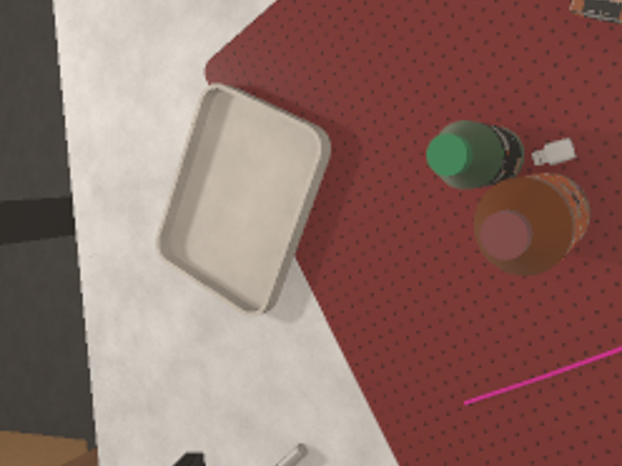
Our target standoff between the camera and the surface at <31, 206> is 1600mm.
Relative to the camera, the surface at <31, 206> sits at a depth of 1653mm.
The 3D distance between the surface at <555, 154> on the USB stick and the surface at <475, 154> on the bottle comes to 115mm.
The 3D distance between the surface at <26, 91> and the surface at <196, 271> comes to 1941mm.
